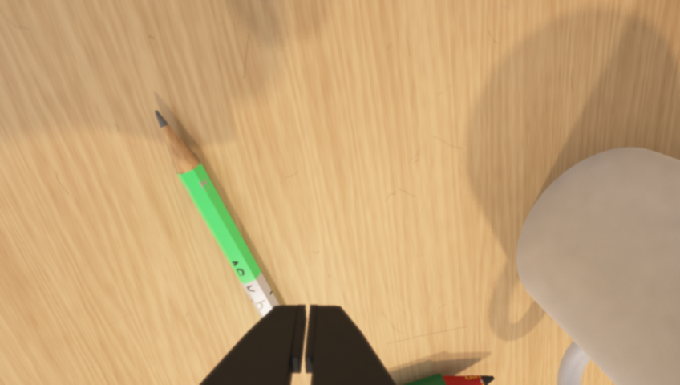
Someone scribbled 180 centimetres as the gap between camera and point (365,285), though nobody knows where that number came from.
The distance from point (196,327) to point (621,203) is 17.6 centimetres.
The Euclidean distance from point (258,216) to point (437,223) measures 7.6 centimetres.
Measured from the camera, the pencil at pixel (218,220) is 15.9 centimetres away.
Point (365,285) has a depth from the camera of 19.2 centimetres.
